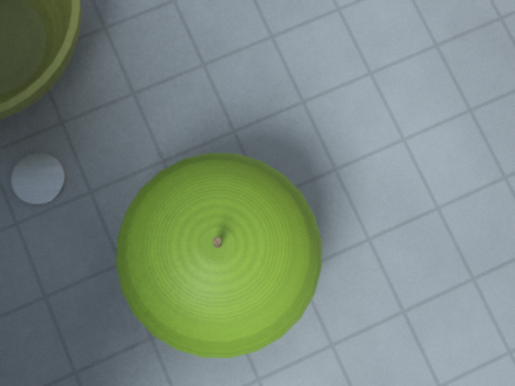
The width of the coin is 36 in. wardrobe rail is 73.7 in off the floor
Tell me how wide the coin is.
That 36 in doesn't fit this picture. I'd estimate 0.9 in.
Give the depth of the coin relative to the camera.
roughly 11.1 in
